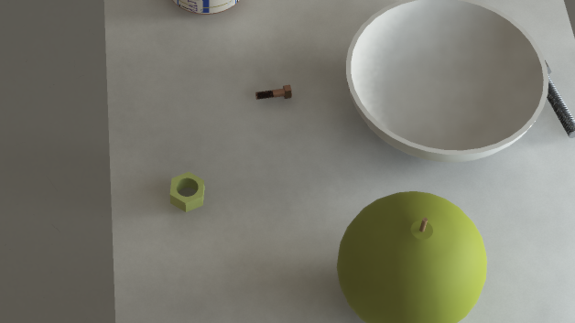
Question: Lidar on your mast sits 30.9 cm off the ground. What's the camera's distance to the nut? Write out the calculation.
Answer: Physical size ≈ 1.9 cm
Endpoints: (170, 192), (203, 192)
Size in the image = 203 - 170 = 33 px
Focal length ≈ 1160 px
Depth = focal length × physical size / size in the image = 1160 × 1.9 / 33 = 66.8 cm
